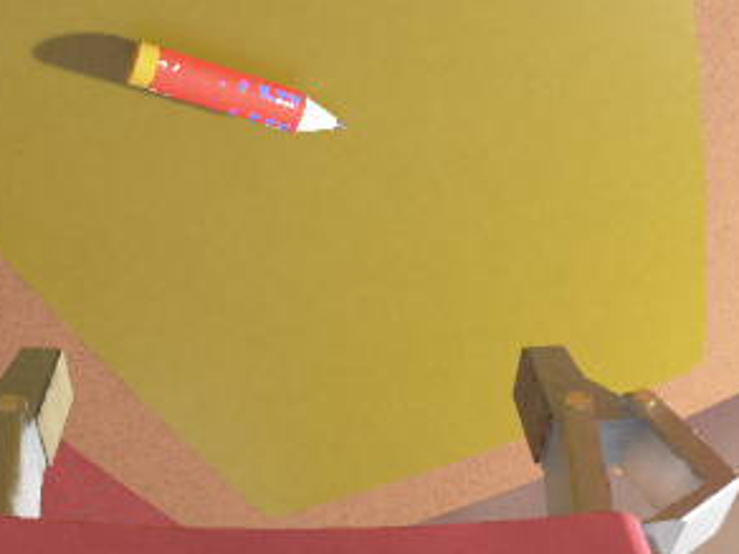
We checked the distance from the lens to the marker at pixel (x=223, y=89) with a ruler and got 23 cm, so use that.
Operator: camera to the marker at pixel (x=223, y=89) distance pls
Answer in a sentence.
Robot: The camera depth at the marker at pixel (x=223, y=89) is 23 cm.
